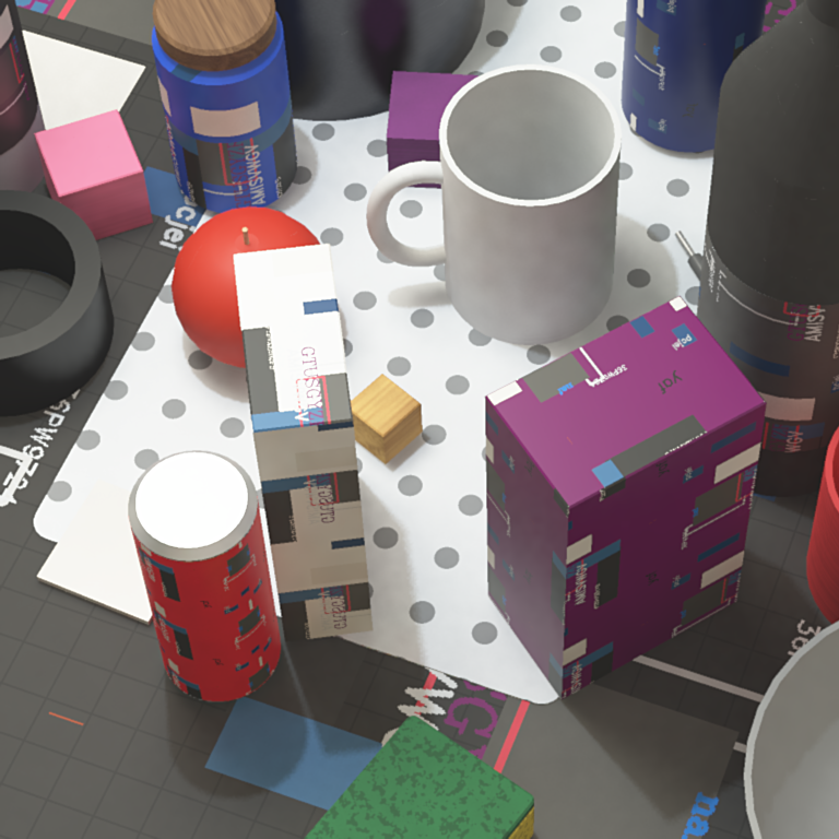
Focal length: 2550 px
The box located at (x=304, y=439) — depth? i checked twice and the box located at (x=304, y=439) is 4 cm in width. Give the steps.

Physical size = 4.0 cm (from the question)
Edge pixels: (254, 448), (354, 436)
Size in pixels = sqrt((354 - 254)**2 + (448 - 436)**2) = 101 px
Distance from the camera = focal length * physical size / size in pixels = 2550 * 4.0 / 101 = 101.0 cm
